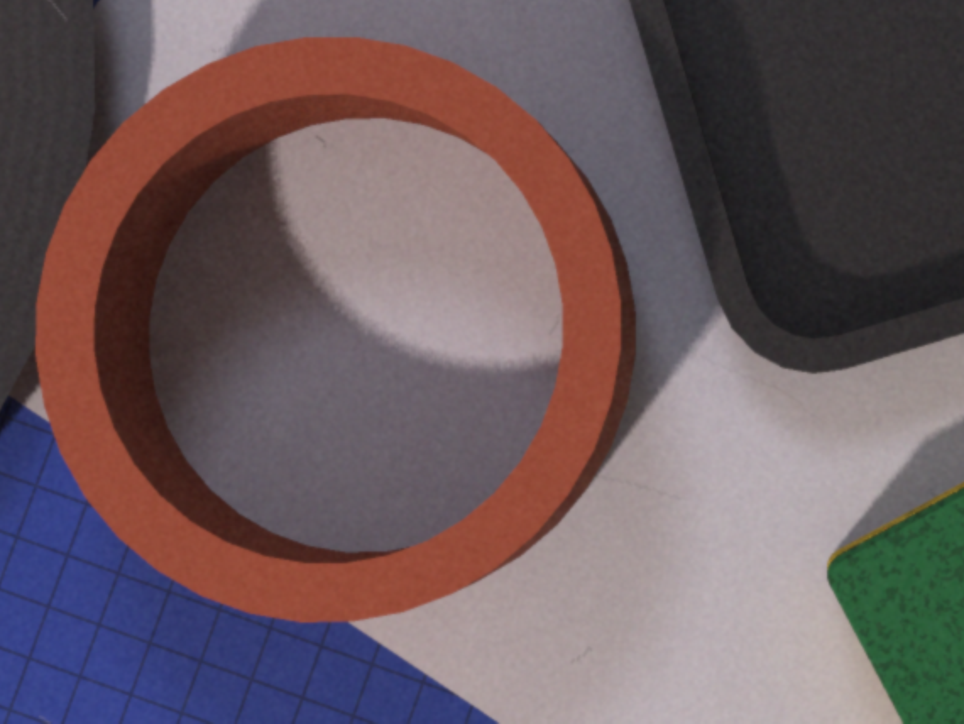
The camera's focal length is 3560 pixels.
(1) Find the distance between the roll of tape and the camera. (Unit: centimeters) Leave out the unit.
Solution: 59.5
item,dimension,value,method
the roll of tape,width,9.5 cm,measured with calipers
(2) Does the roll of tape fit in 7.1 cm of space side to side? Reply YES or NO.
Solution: NO
